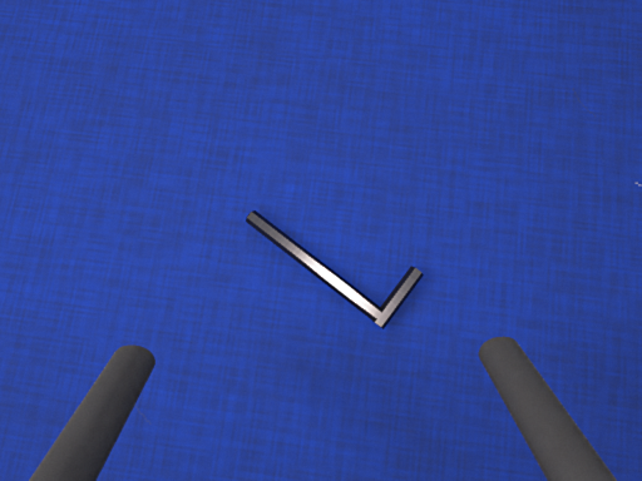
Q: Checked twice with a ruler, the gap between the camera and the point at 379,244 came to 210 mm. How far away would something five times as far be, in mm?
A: 1050
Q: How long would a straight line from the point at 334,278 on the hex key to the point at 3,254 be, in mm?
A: 180
